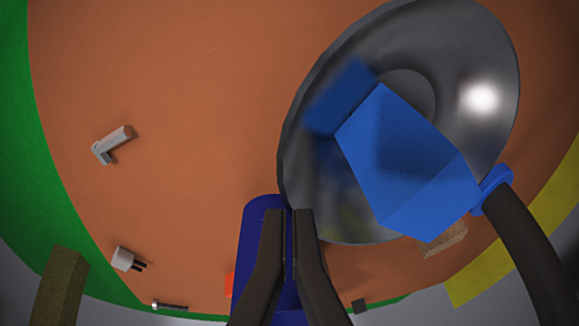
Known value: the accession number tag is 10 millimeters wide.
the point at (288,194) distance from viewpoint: 114 millimeters
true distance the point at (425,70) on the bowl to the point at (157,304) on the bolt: 517 millimeters
